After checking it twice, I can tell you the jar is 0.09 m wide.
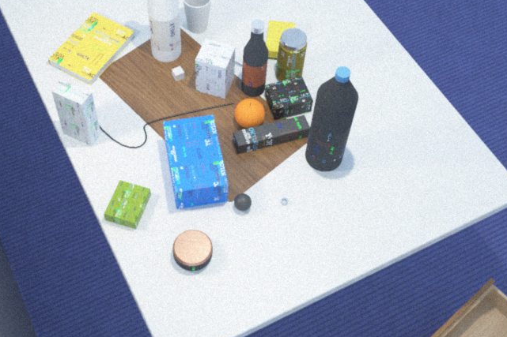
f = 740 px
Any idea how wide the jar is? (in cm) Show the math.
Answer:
Physical span = 9.0 cm (as stated)
Answer: 9.0 cm
